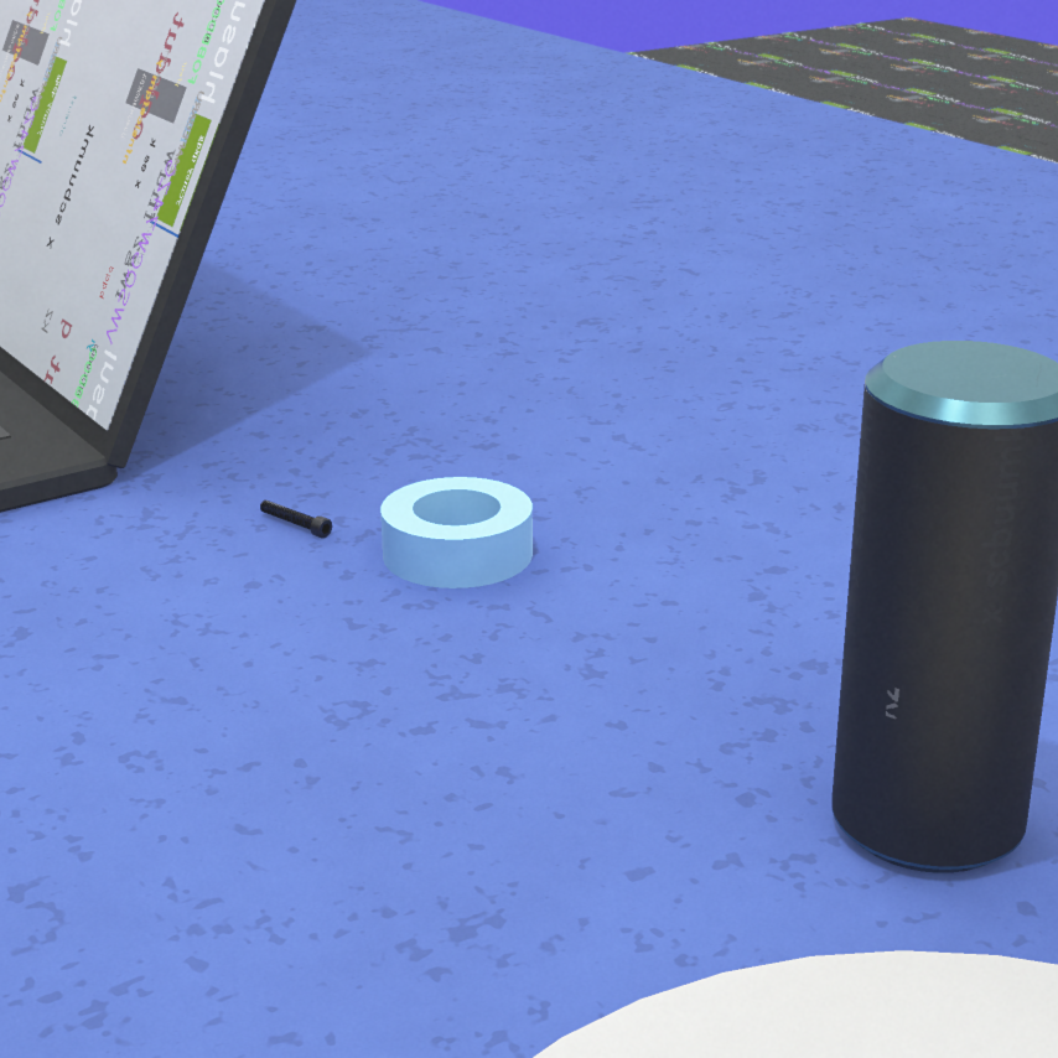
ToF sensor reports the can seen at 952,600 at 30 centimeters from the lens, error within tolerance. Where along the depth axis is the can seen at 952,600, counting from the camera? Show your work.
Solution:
Depth ≈ 30.0 cm (your figure)
So the depth is 30.0 cm.
